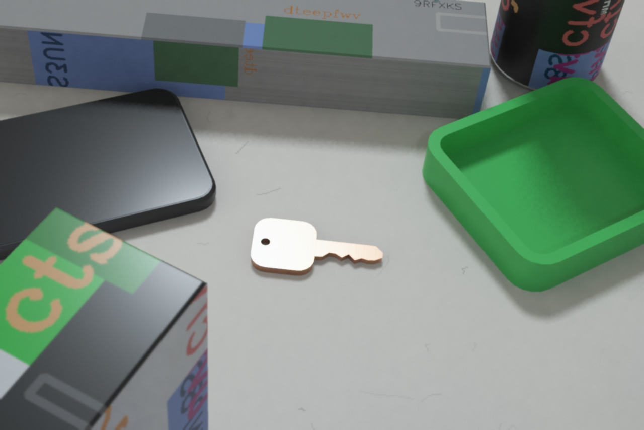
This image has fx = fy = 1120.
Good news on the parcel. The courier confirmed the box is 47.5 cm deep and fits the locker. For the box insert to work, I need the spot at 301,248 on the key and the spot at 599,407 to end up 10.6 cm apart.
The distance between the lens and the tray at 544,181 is 48 cm.
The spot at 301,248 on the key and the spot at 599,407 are 12.9 cm apart.
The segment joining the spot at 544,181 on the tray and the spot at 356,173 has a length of 8.1 cm.
